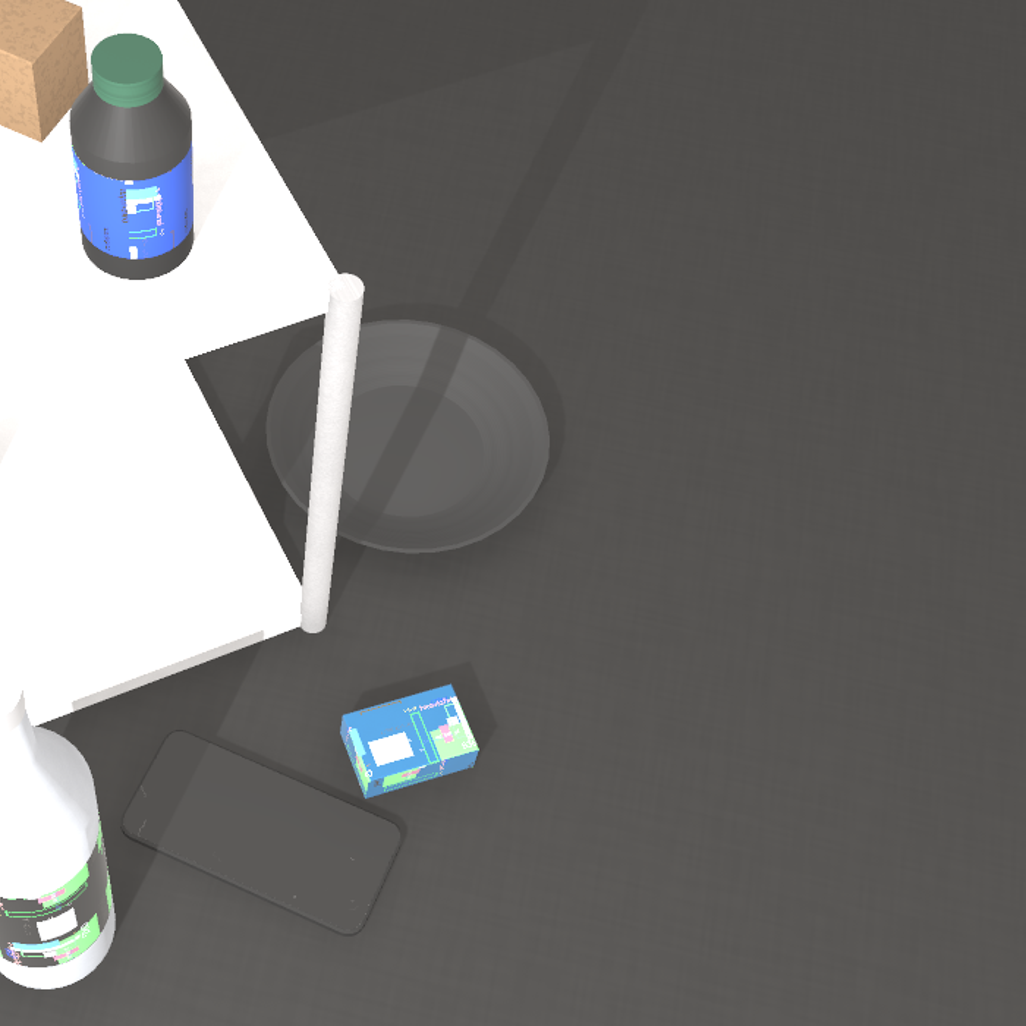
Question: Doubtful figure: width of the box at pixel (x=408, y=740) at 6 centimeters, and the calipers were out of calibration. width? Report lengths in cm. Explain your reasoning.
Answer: Distance from the camera ~ 100.3 cm
Opposite edges: (397, 700), (421, 781)
Size in the image = sqrt((421 - 397)**2 + (781 - 700)**2) = 84 px
Focal length ~ 1680 px
Actual size = distance from the camera * size in the image / focal length = 100.3 * 84 / 1680 = 5.0 cm
